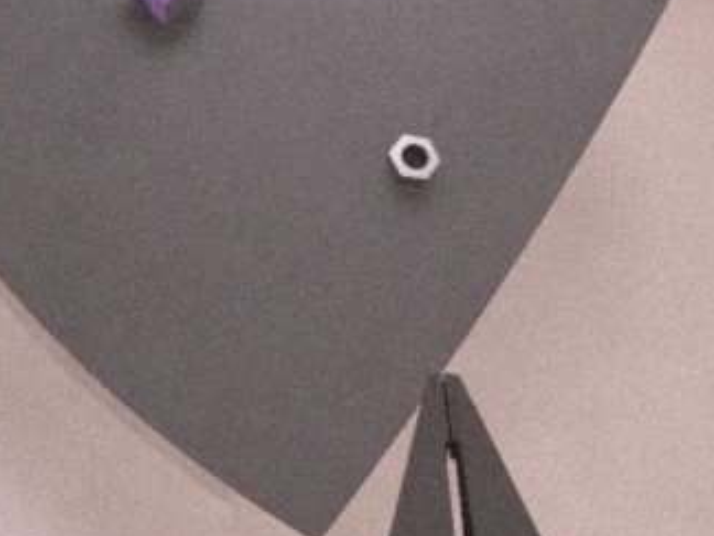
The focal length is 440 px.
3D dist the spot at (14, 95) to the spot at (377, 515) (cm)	98.4
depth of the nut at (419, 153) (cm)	25.2
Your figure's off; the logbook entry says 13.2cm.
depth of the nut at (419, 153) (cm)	13.2
